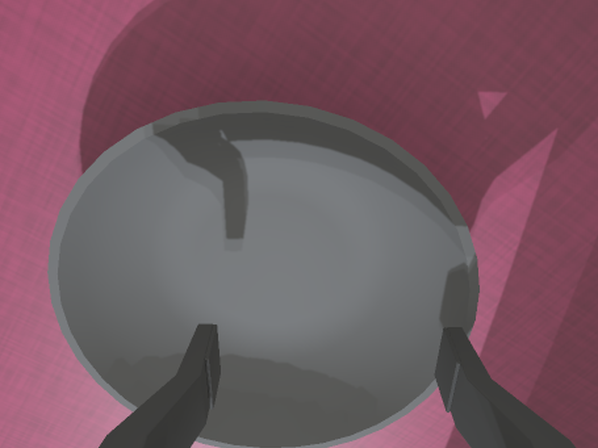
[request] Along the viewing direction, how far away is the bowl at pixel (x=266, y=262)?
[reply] Approximately 0.177 meters.
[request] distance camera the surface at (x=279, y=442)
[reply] About 0.184 meters from the camera.
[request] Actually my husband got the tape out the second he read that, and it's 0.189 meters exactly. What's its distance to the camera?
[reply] The answer is 0.189 meters.
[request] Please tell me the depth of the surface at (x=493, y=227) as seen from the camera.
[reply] 0.178 meters from the camera.
